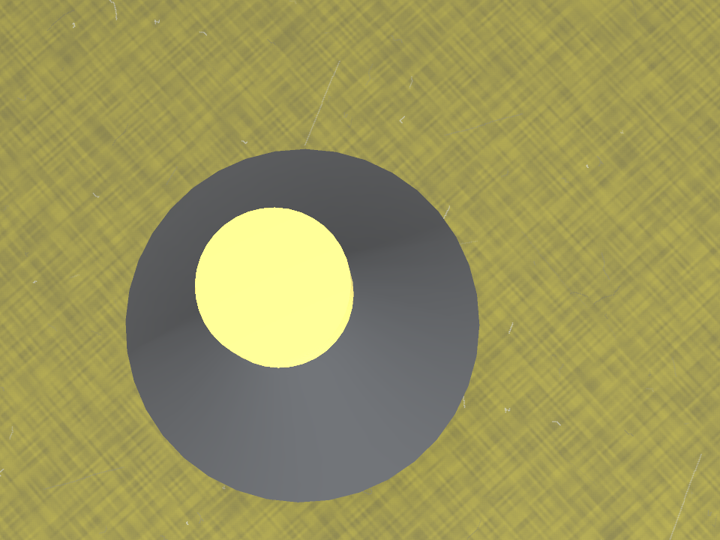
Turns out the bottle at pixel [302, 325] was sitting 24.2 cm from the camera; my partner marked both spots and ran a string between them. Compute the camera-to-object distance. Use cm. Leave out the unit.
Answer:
24.2
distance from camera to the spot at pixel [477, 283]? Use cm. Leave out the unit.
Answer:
52.8
